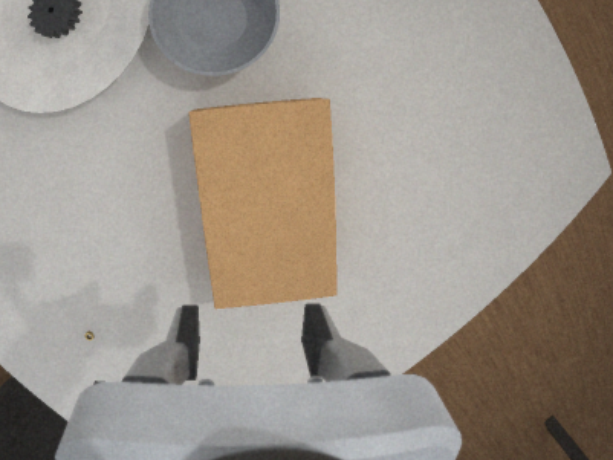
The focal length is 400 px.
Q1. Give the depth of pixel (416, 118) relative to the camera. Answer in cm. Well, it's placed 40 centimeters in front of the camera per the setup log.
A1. 40cm

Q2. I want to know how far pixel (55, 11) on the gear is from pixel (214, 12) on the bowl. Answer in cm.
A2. approximately 15.2cm

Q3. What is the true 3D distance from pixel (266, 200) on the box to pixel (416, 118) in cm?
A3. approximately 18.4cm

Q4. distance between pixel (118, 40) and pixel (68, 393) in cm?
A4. approximately 44.4cm

